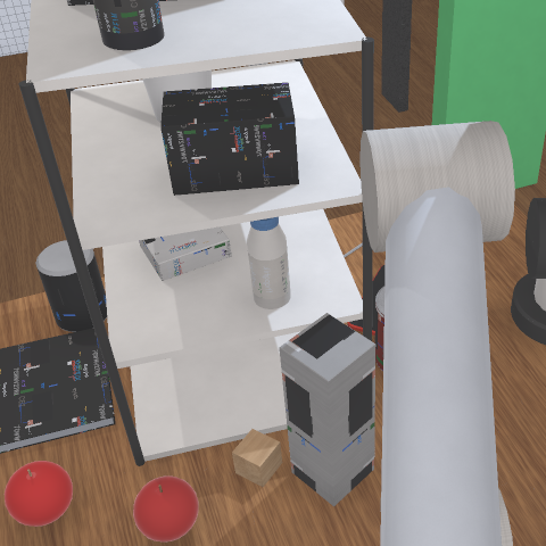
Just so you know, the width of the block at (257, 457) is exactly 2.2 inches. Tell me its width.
The answer is 2.2 inches.
